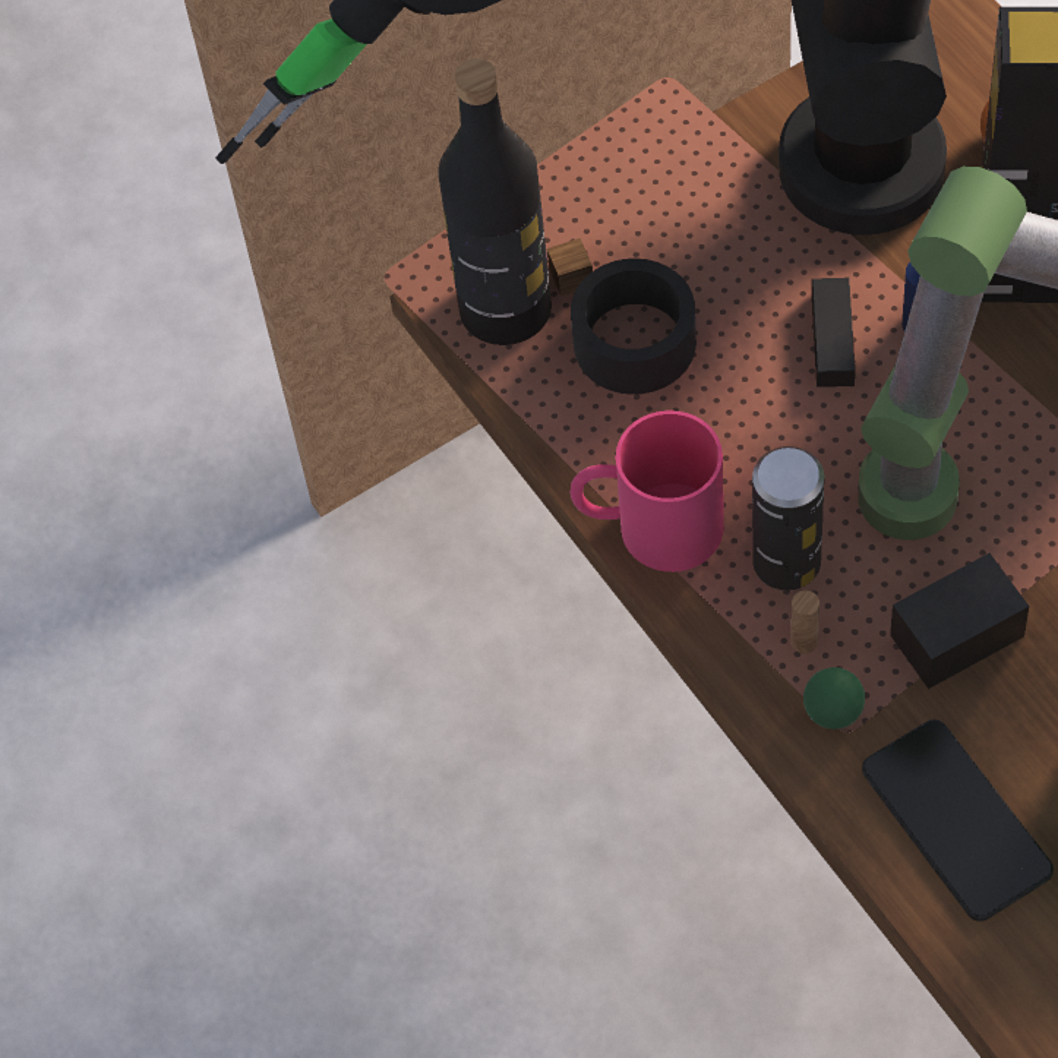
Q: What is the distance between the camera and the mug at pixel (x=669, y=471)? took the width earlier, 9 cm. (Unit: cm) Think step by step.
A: Physical span = 9.0 cm (given)
Opposite edges: (618, 442), (719, 543)
Span in pixels = sqrt((719 - 618)^2 + (543 - 442)^2) = 143 px
Focal length: about 2960 px
Distance from the camera = focal length * physical span / span in pixels = 2960 * 9.0 / 143 = 186.3 cm
